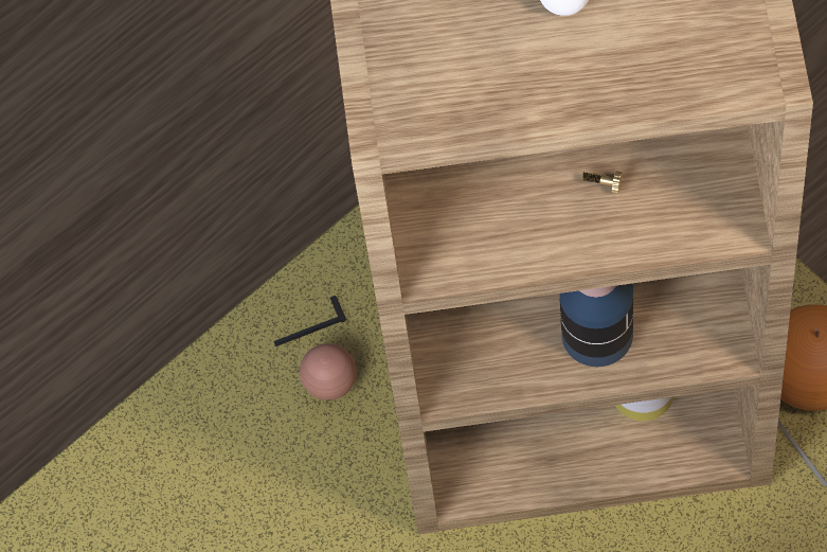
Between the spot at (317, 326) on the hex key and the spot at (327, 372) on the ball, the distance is 0.07 metres.
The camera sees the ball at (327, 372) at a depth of 2.18 metres.
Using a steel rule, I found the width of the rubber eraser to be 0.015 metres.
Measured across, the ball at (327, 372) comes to 0.04 metres.
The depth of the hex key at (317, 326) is 2.24 metres.
